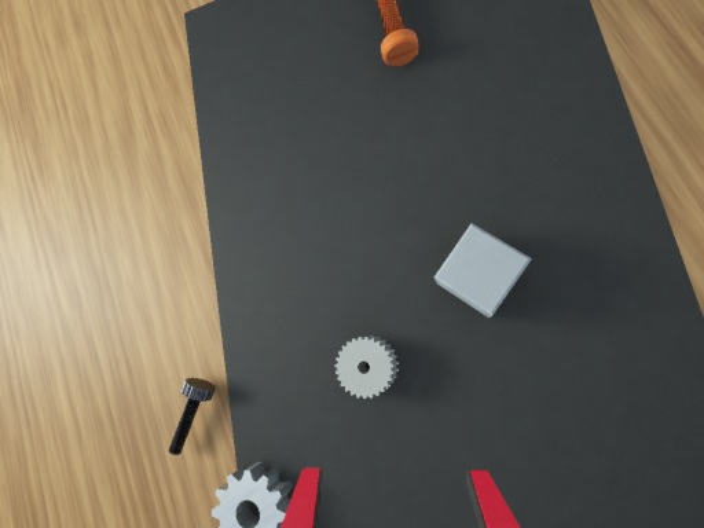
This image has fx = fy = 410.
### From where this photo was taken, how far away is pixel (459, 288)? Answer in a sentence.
It's 20.1 centimetres away.

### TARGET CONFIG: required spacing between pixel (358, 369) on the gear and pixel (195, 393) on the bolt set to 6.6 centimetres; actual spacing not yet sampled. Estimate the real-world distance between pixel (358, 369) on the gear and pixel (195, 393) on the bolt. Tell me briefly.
10.3 centimetres or so.

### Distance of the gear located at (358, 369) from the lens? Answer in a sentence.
That's 22.3 centimetres.

